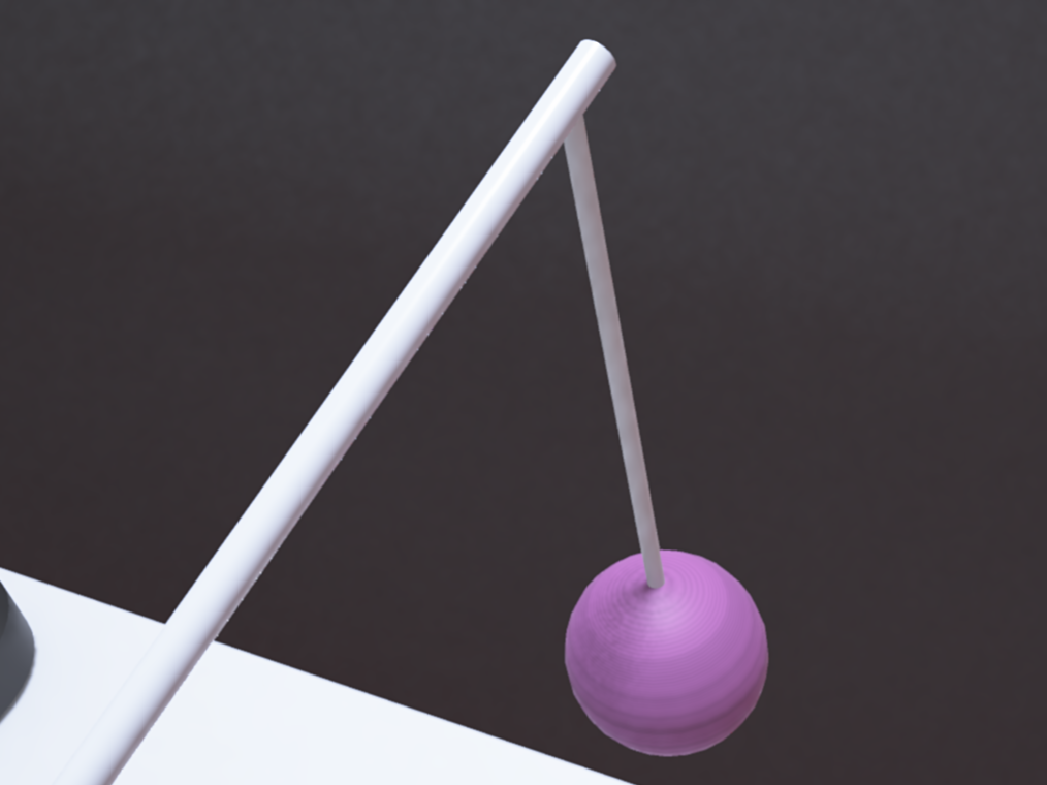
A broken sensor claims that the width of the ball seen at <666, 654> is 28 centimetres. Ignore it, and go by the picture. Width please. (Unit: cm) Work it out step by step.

Distance from the camera ≈ 27.4 cm
Edge pixels: (565, 653), (767, 653)
Apparent size = 767 − 565 = 202 px
Focal length ≈ 1330 px
True size = distance from the camera × apparent size / focal length = 27.4 × 202 / 1330 = 4.2 cm
